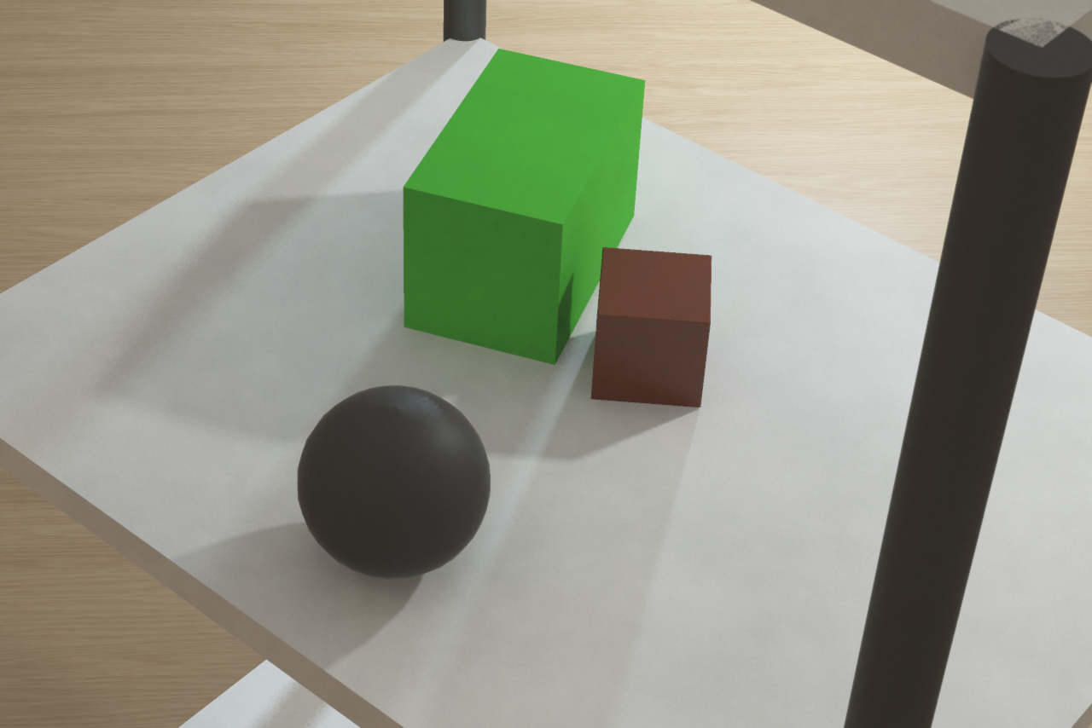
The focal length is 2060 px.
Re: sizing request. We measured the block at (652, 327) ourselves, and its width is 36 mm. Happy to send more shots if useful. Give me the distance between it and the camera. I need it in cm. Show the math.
Real size = 3.6 cm (your figure)
Edges: (597, 323), (709, 331)
Apparent size = sqrt((709 - 597)^2 + (331 - 323)^2) = 112 px
Distance = focal length * real size / apparent size = 2060 * 3.6 / 112 = 66.2 cm
